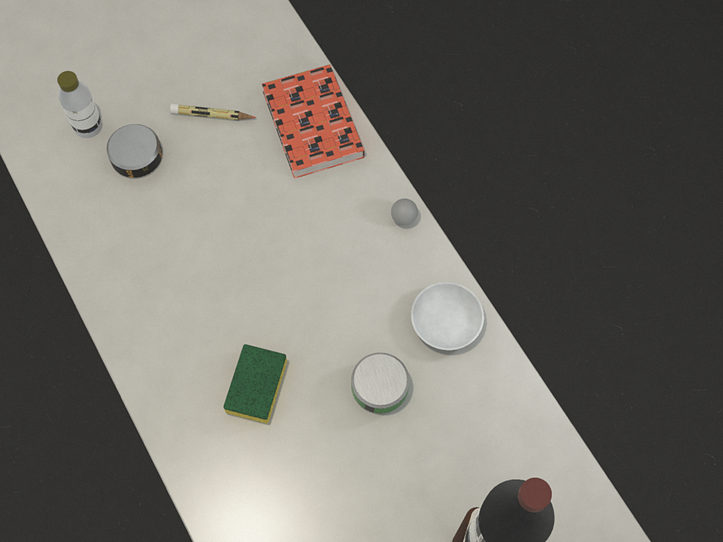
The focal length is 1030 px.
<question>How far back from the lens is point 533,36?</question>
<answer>about 258.2cm</answer>
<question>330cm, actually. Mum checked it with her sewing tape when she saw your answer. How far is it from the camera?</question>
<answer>330cm</answer>
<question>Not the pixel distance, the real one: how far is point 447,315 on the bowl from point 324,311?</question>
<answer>about 24cm</answer>
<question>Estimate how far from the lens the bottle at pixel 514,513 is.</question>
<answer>about 130.9cm</answer>
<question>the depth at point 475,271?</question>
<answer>about 297.1cm</answer>
